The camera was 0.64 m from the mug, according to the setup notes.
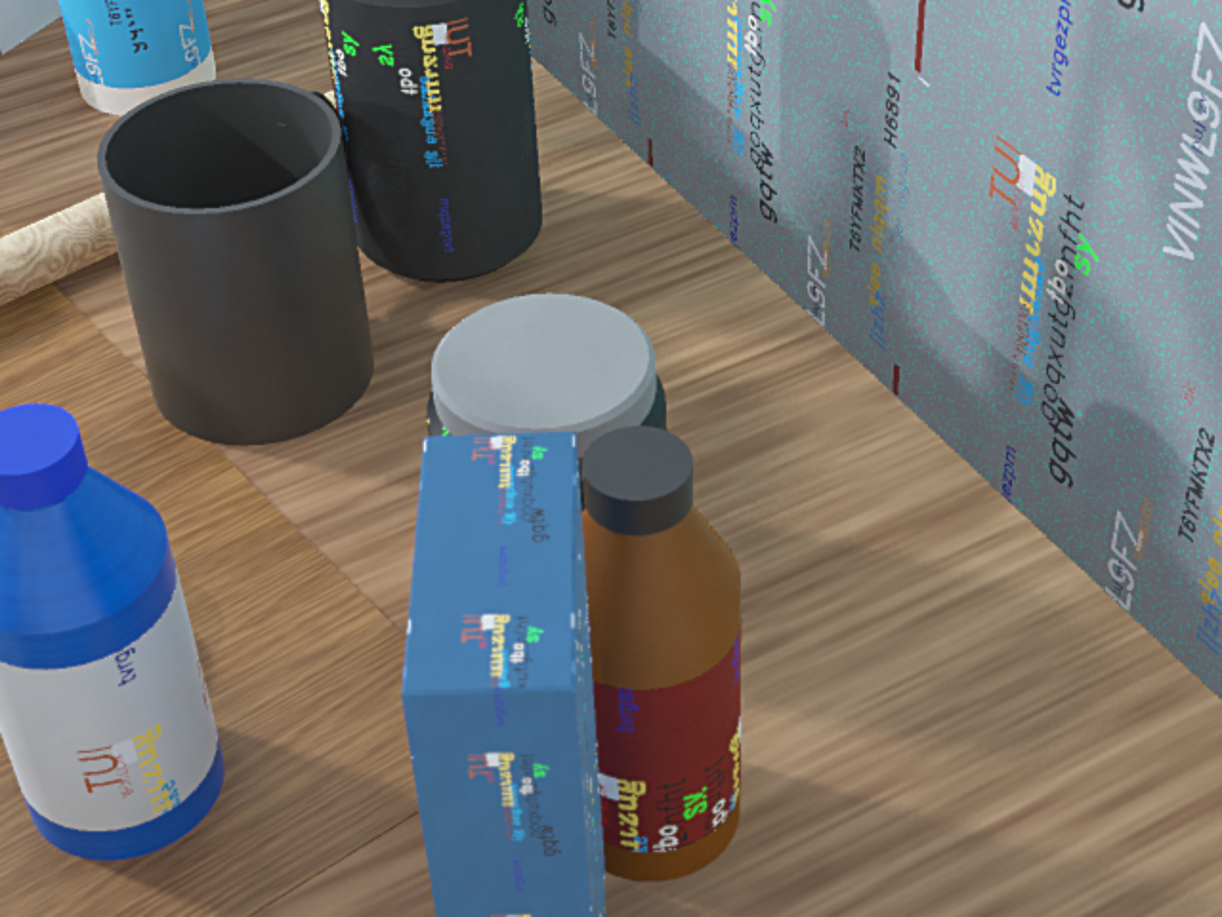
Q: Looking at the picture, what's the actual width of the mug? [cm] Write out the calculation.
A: Depth ≈ 64.0 cm (given)
Endpoints: (128, 289), (353, 234)
Size in pixels = sqrt((353 - 128)^2 + (289 - 234)^2) = 232 px
Focal length ≈ 2080 px
True size = depth * size in pixels / focal length = 64.0 * 232 / 2080 = 7.1 cm
